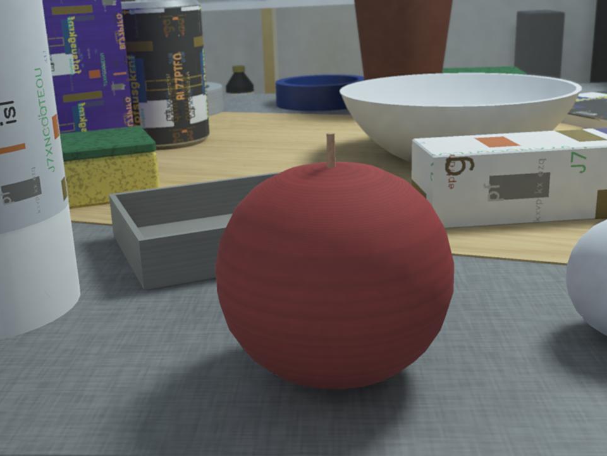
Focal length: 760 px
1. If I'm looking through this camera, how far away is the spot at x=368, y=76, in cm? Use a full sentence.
The camera is separated from the spot at x=368, y=76 by 66.9 cm.
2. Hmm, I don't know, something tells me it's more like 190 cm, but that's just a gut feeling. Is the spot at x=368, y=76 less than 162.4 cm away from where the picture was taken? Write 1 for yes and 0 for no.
1
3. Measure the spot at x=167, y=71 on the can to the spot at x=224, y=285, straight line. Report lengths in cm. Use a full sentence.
Going straight from the spot at x=167, y=71 on the can to the spot at x=224, y=285 covers 37.6 cm.
